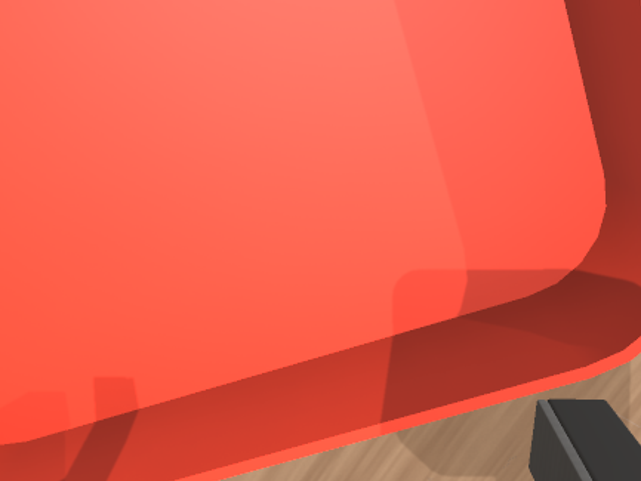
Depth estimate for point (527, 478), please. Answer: 299 mm
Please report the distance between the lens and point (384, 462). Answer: 296 mm
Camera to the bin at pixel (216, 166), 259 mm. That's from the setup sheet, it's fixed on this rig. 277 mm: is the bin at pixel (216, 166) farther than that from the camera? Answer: no
